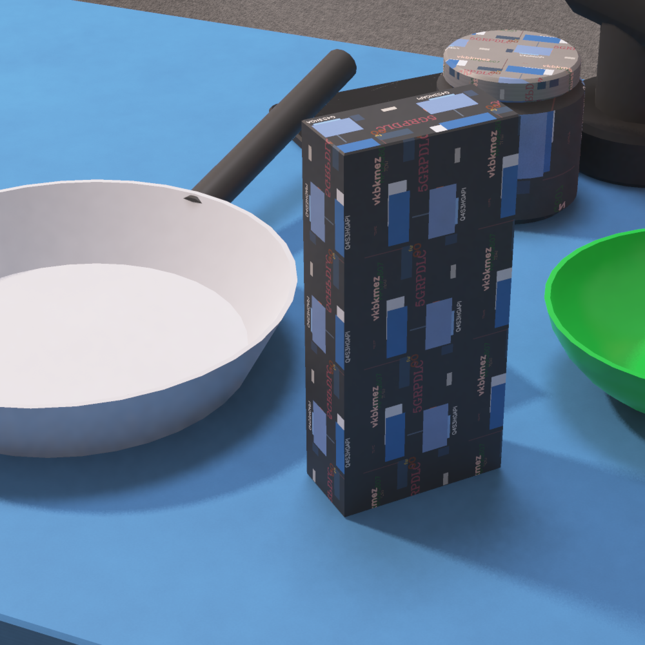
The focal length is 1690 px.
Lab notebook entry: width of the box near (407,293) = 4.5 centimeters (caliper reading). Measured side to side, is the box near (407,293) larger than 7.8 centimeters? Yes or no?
no
